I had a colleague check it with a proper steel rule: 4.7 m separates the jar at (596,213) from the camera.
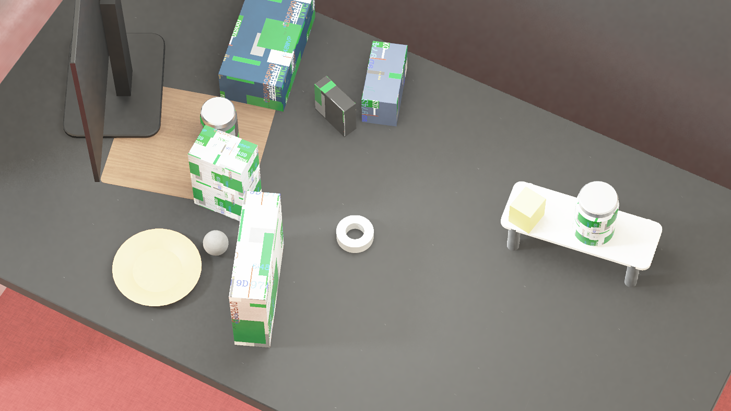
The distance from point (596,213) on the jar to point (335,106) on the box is 0.69 m.
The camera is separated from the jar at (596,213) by 4.7 m.
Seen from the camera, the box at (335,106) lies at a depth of 5.01 m.
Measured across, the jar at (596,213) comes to 0.09 m.
